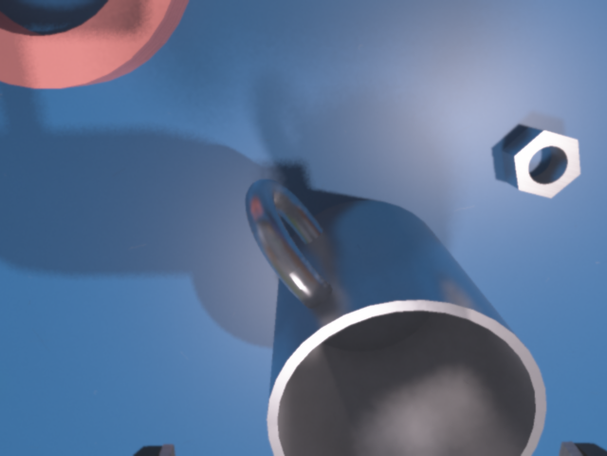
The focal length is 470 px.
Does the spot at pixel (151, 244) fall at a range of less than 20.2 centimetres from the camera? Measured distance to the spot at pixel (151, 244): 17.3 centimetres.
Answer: Yes.
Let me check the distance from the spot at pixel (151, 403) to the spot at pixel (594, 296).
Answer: I get 18.3 centimetres.
